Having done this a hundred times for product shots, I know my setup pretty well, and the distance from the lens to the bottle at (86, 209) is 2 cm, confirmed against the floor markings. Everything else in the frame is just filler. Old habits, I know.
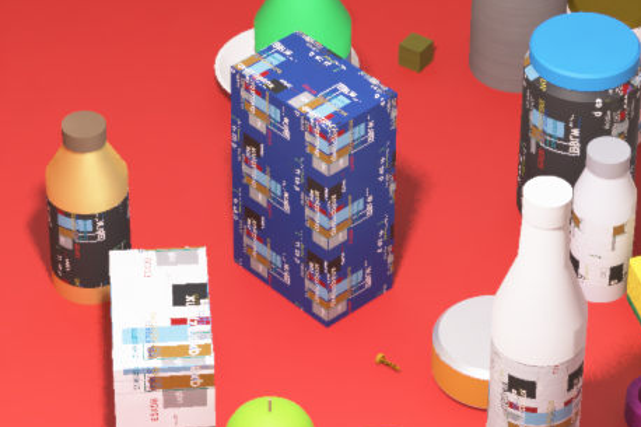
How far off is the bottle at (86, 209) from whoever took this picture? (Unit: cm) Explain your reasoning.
2 cm can't be right, so I'll go by the picture.
Real size ~ 5.4 cm
Edges: (48, 210), (128, 205)
Size in pixels = sqrt((128 - 48)**2 + (210 - 205)**2) = 80 px
Focal length ~ 2950 px
Depth = focal length * real size / size in pixels = 2950 * 5.4 / 80 = 199.1 cm
